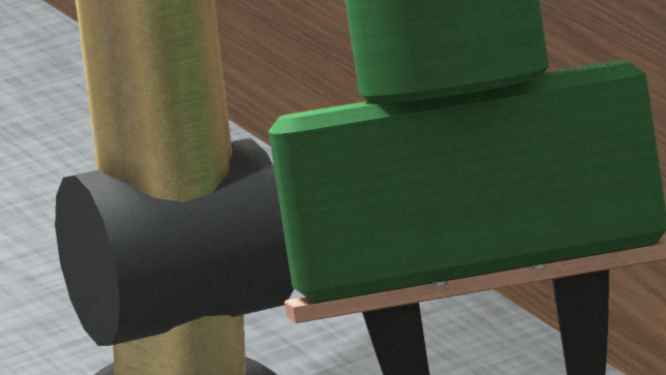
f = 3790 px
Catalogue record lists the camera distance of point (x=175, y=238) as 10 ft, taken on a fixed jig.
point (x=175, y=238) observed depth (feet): 10
